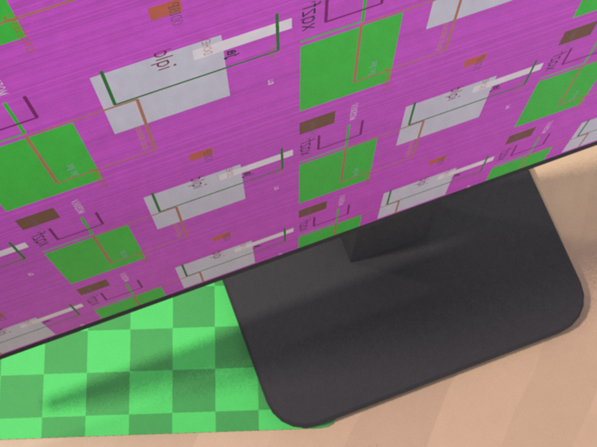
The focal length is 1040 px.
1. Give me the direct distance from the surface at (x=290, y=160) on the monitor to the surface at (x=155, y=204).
2.3 inches
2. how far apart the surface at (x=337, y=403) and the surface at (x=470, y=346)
3.7 inches
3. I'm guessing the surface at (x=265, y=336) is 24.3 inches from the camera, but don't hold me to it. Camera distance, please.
Close to 26.3 inches.
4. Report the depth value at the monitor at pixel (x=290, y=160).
Looks like 16.7 inches.
